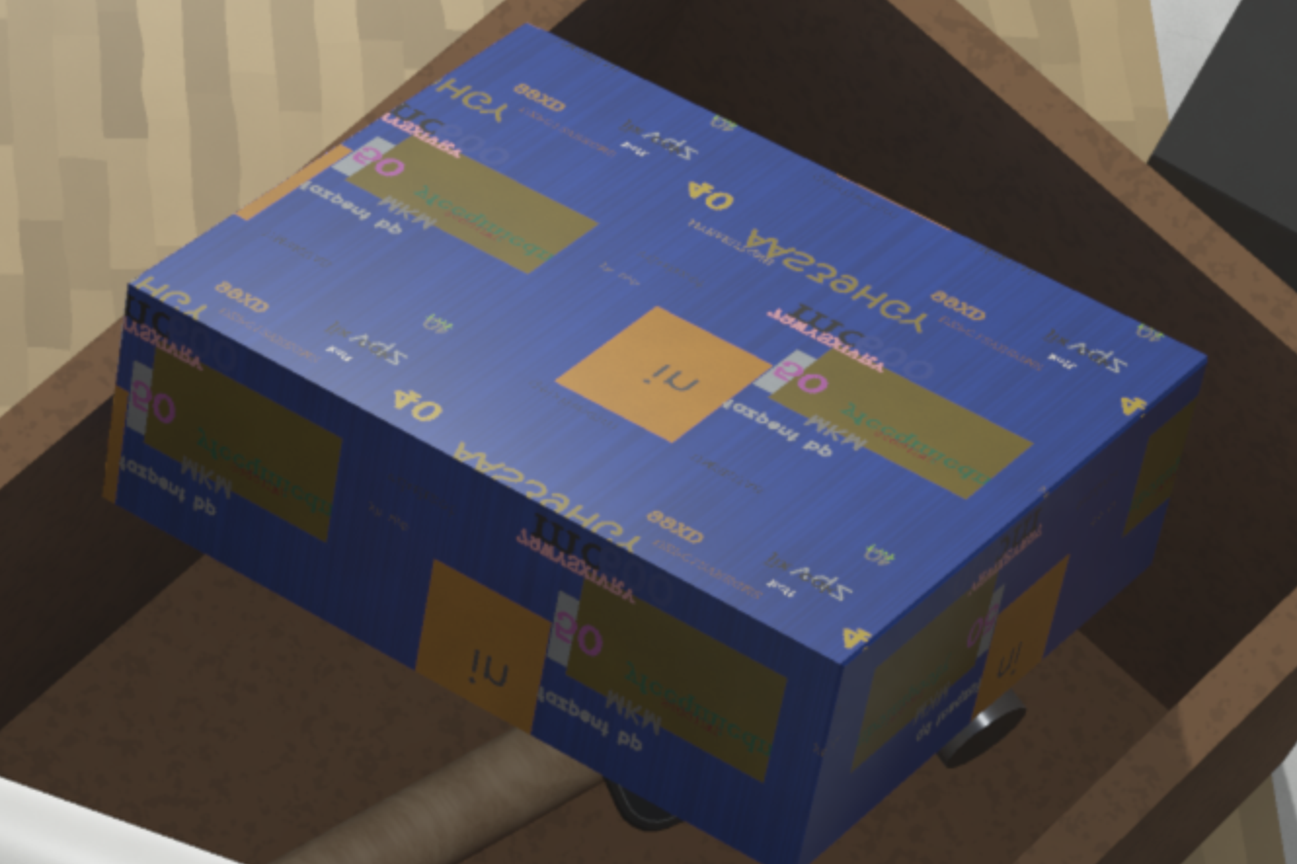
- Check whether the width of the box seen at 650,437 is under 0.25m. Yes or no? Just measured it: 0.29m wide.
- no
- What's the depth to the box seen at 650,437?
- roughly 1.67m
